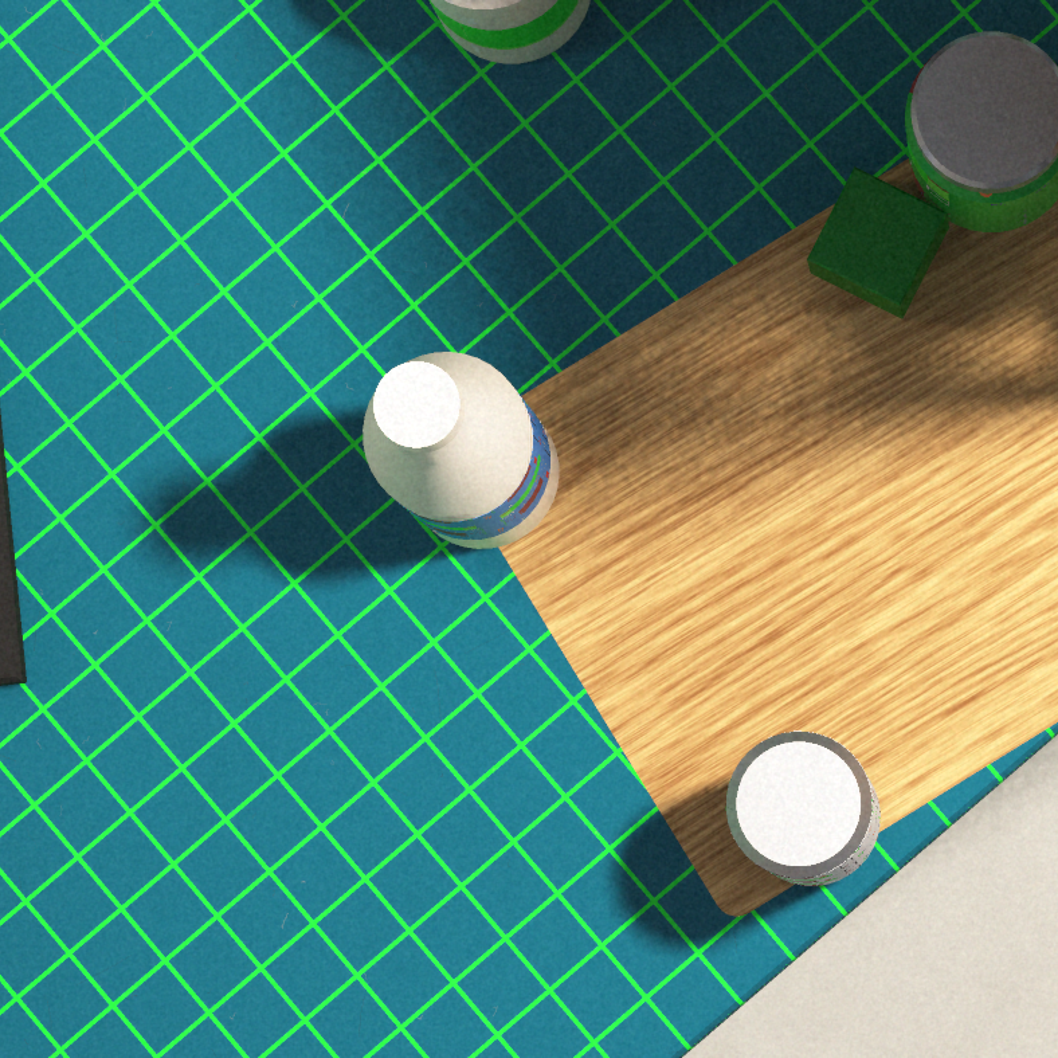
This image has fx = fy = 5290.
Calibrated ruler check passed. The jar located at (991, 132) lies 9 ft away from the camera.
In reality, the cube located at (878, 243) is 0.2 ft wide.
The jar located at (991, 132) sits 9 ft from the camera.
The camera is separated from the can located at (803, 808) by 8.8 ft.
